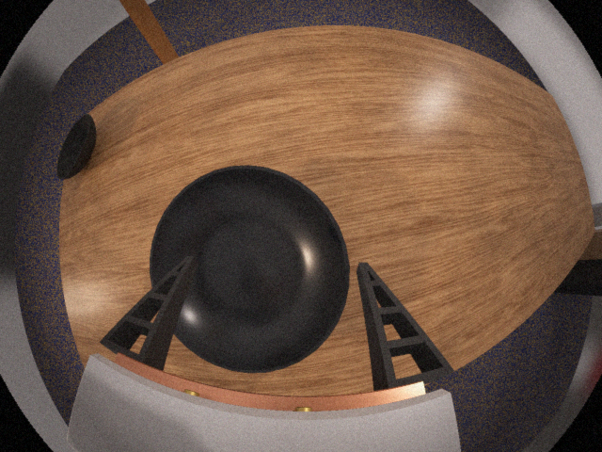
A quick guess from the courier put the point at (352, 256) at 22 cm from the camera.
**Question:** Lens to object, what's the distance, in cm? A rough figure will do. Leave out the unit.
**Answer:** 18

